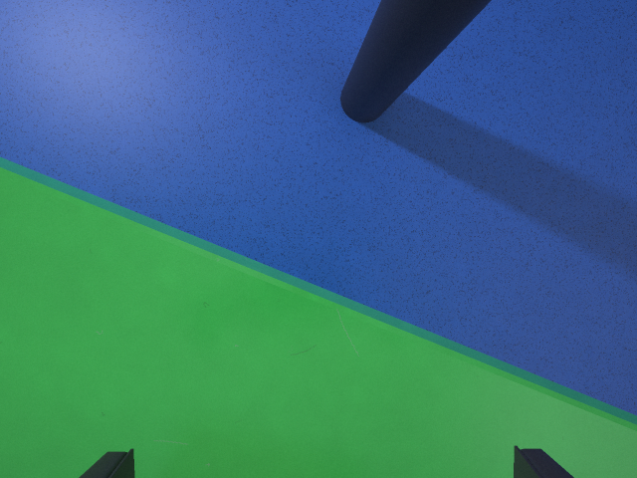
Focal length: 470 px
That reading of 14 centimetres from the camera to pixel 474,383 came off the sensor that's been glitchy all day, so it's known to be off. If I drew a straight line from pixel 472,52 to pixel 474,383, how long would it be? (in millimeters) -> About 875 mm
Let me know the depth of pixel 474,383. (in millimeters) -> About 178 mm
